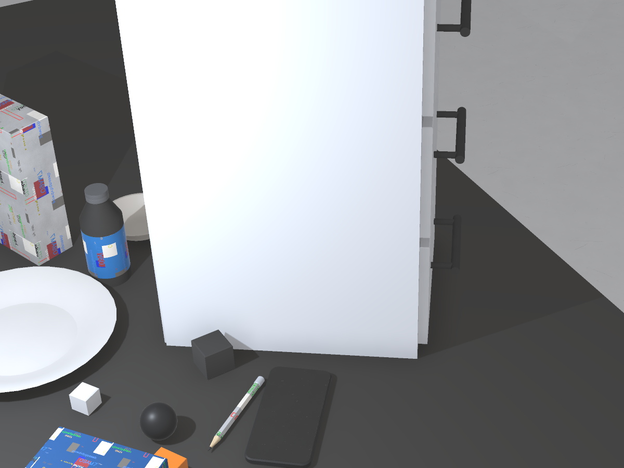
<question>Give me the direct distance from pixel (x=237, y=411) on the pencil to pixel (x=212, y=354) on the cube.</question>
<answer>roughly 8 cm</answer>
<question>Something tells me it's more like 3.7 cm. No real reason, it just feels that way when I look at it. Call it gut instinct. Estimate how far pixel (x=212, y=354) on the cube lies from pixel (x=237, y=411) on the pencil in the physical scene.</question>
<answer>roughly 8 cm</answer>
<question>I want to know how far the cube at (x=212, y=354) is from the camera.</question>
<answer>roughly 137 cm</answer>
